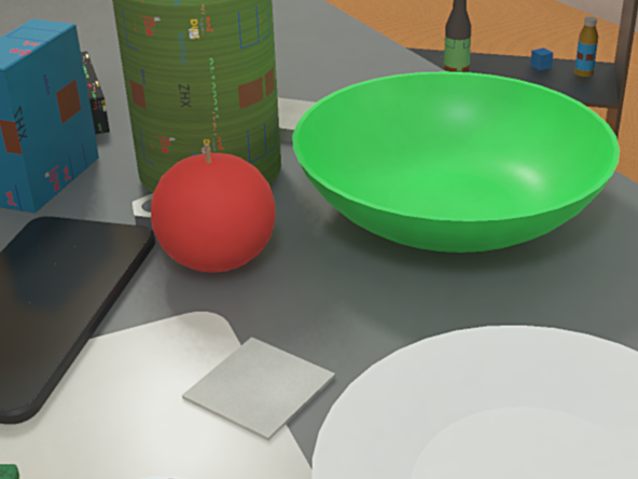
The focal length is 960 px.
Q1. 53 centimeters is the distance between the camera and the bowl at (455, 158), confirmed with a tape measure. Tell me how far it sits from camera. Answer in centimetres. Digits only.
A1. 53

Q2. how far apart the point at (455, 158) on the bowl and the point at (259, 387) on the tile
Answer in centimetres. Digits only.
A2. 20.7

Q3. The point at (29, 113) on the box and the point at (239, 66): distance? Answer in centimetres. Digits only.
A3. 10.7

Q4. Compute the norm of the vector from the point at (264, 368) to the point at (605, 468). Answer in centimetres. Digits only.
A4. 13.9

